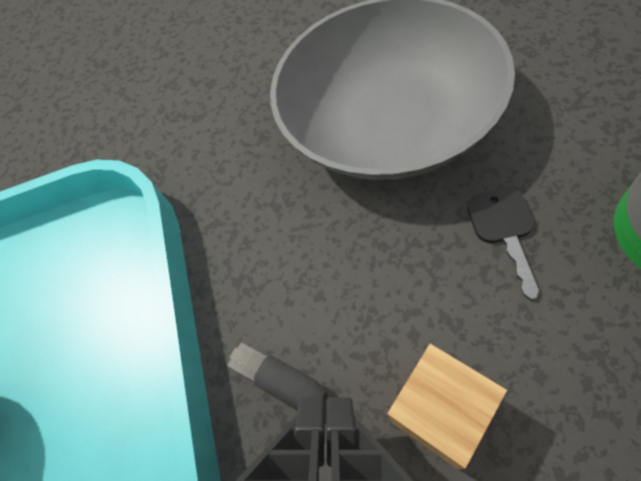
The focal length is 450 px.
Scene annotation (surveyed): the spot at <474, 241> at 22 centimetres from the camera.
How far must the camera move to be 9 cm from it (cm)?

13 cm

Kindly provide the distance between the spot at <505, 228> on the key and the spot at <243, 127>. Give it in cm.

around 16.4 cm

